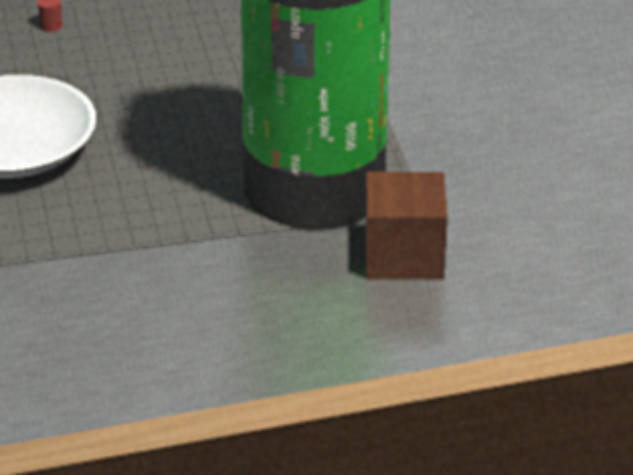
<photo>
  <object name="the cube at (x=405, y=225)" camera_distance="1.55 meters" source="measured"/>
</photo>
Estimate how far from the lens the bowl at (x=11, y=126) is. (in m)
about 1.71 meters

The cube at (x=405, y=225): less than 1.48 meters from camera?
no

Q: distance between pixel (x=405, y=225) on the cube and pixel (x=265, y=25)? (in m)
about 0.16 meters

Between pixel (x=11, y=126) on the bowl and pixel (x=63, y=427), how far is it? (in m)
about 0.34 meters

